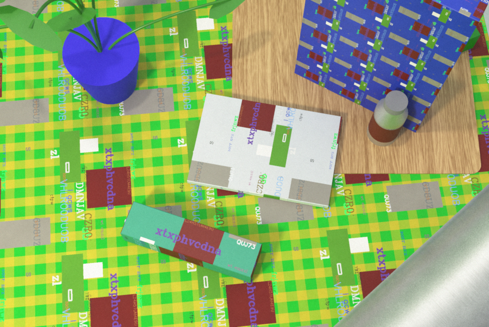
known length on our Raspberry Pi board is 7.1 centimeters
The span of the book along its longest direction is 19.8 centimeters.
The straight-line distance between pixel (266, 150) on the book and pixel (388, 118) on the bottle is 17.7 centimeters.
